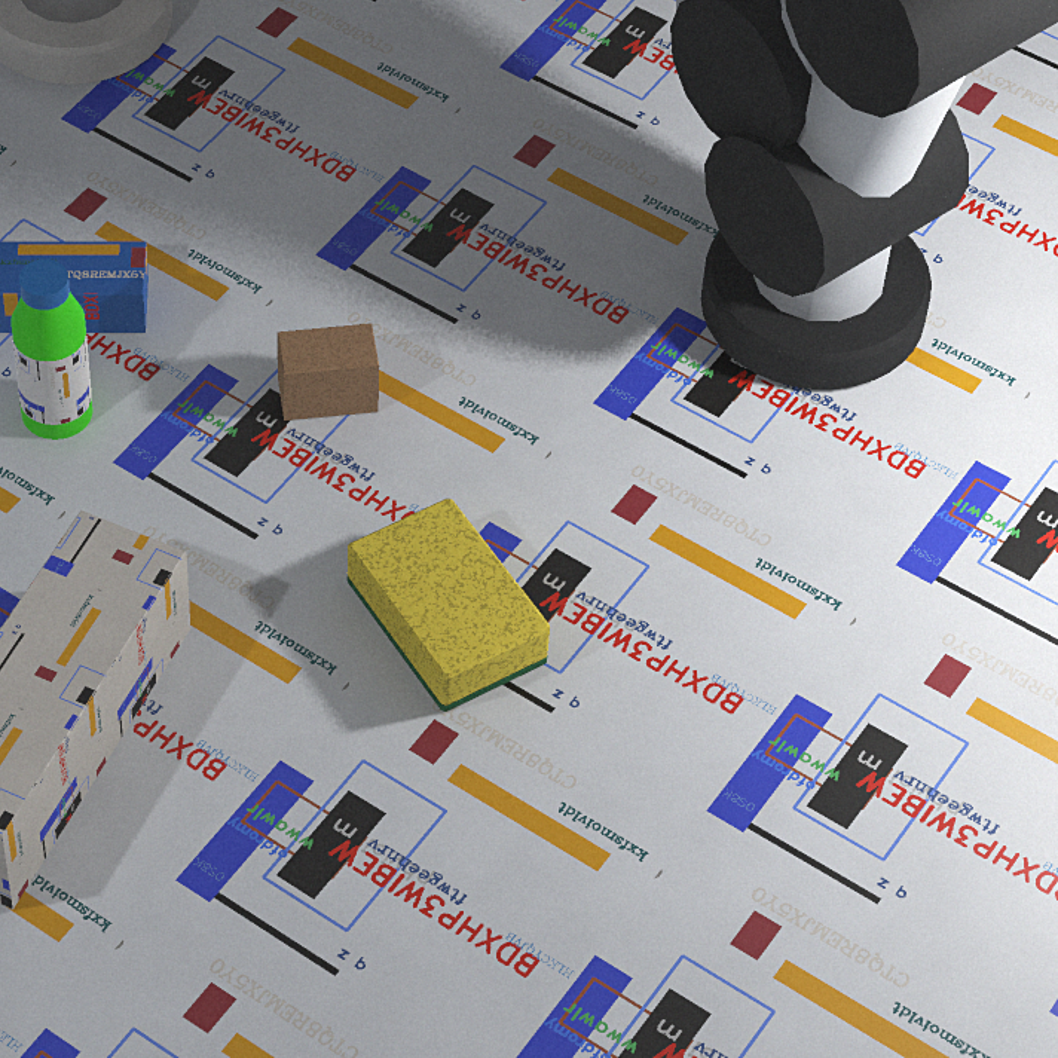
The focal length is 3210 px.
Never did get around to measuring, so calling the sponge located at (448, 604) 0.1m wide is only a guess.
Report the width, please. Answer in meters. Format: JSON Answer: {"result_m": 0.08}
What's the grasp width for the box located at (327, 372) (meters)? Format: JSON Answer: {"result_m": 0.06}
